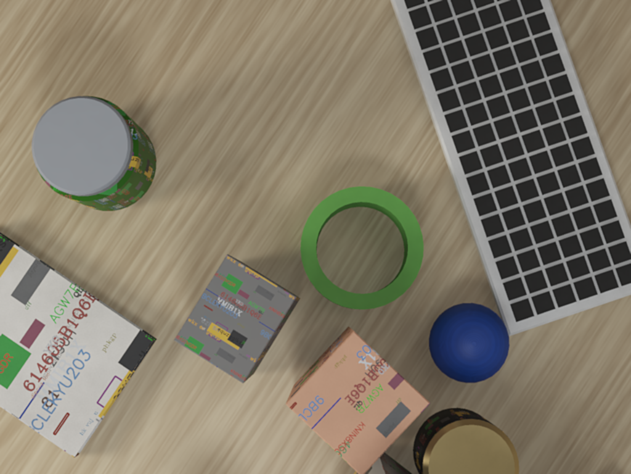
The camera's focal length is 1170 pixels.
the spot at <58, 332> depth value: 39 in
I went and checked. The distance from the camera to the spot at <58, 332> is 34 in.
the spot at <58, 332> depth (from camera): 34 in
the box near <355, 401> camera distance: 27 in
